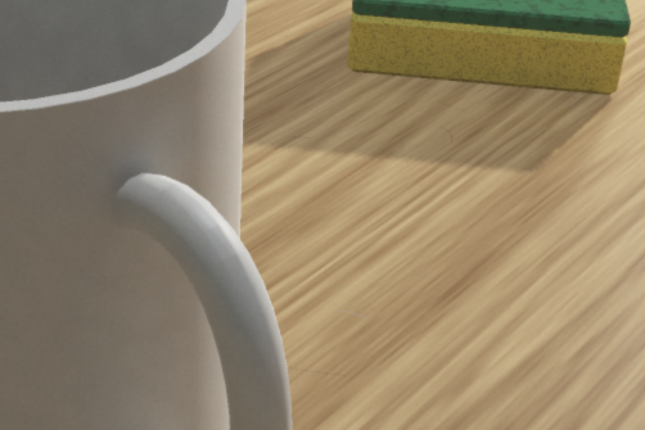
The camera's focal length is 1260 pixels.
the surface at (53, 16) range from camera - 26.7 centimetres
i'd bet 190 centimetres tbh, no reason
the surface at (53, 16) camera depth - 26.7 centimetres
